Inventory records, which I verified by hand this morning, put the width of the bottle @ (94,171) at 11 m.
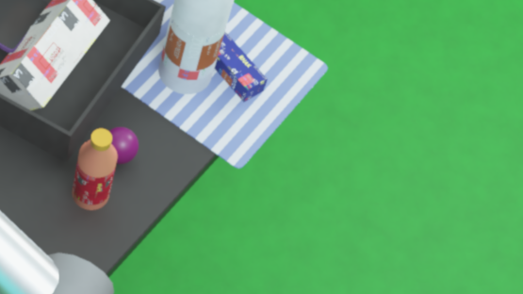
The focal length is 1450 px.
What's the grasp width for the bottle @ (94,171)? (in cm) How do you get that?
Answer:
11 m can't be right, so I'll go by the picture.
Depth ≈ 210.8 cm
Edge pixels: (76, 165), (113, 173)
Apparent size = √((113 − 76)² + (173 − 165)²) = 38 px
Real size = depth × apparent size / focal length = 210.8 × 38 / 1450 = 5.5 cm
